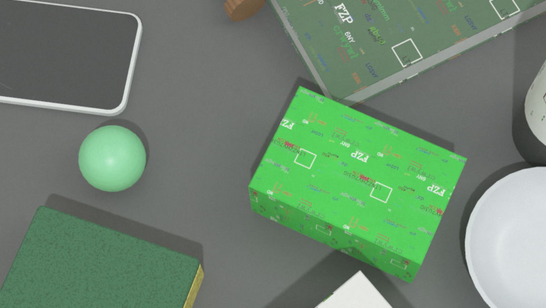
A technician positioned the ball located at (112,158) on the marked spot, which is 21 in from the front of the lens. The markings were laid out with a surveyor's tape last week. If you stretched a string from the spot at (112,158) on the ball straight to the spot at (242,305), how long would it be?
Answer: 4.3 in
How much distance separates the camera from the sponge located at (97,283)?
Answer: 20.3 in
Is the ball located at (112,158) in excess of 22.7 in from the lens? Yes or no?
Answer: no
